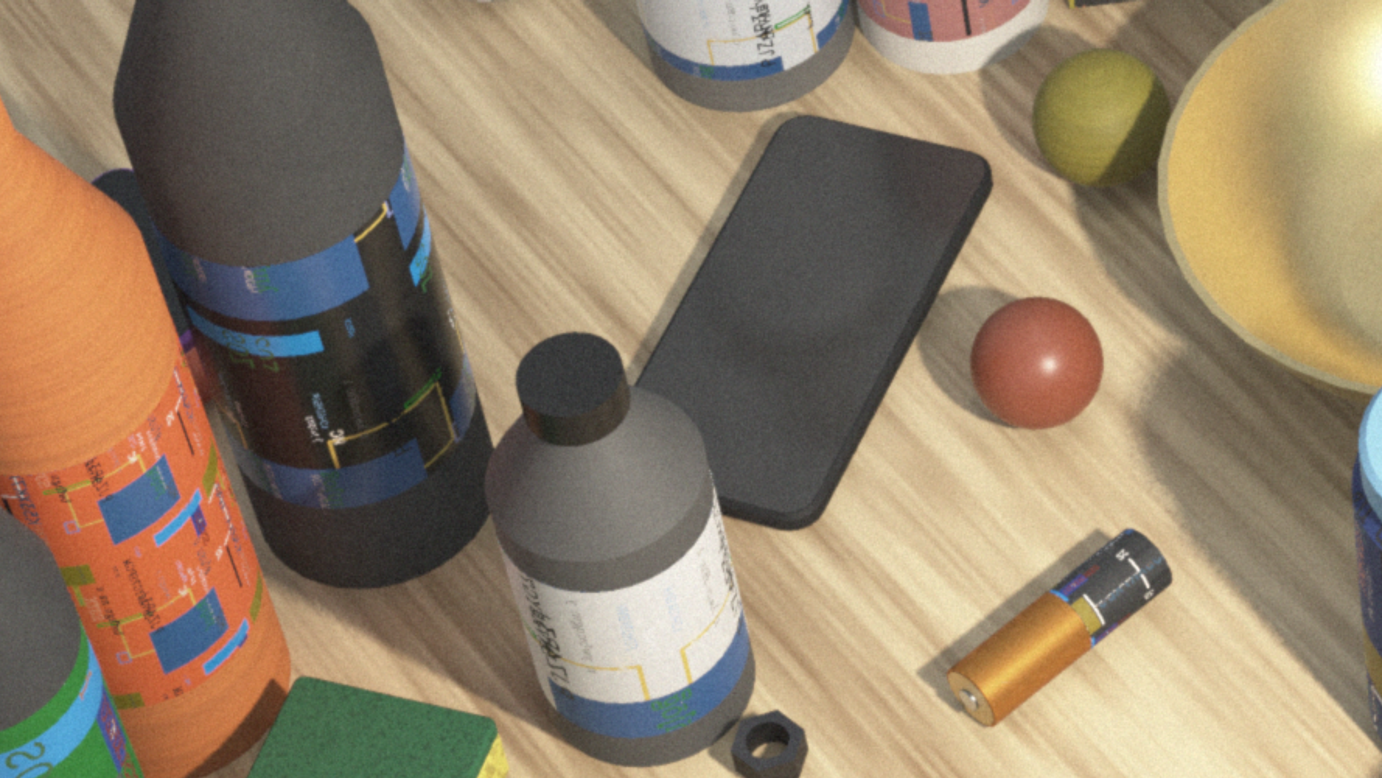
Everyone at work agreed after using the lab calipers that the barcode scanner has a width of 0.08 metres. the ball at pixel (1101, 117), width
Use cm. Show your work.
Distance: about 156.3 cm
Endpoints: (1033, 117), (1169, 117)
Size in pixels = 1169 - 1033 = 136 px
Focal length: about 5110 px
Physical size = distance * size in pixels / focal length = 156.3 * 136 / 5110 = 4.2 cm
